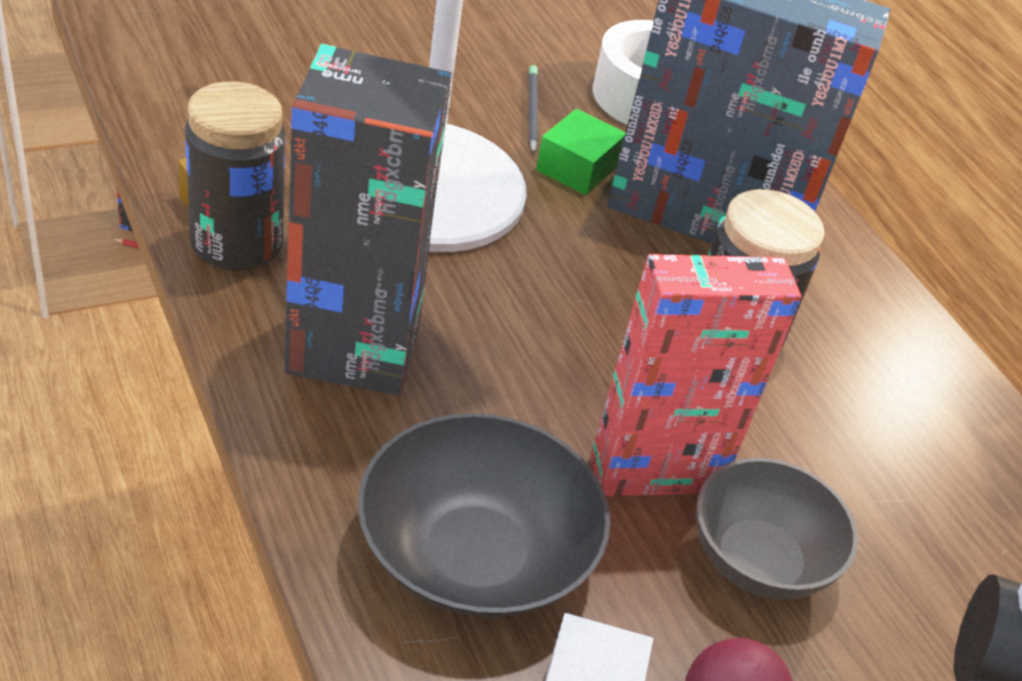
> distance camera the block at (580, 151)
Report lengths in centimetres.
104.9 cm.
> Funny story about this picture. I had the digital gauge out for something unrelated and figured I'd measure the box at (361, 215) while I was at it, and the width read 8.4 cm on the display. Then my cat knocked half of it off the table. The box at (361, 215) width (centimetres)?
8.4 cm.
